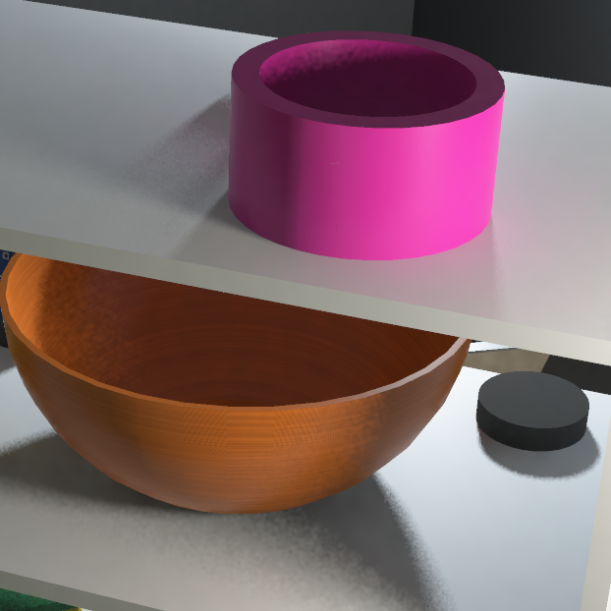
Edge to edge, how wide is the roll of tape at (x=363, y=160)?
93 millimetres.
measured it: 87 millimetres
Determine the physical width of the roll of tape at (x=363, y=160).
87 millimetres.
